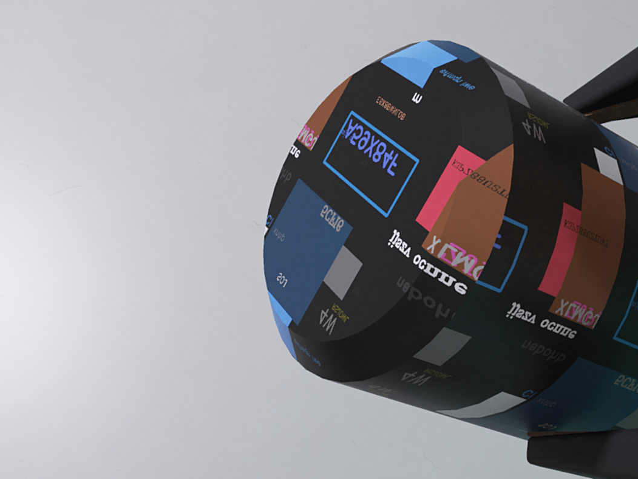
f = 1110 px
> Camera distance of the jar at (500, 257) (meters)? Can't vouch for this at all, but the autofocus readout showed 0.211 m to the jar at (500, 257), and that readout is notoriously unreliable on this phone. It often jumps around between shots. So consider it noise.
0.181
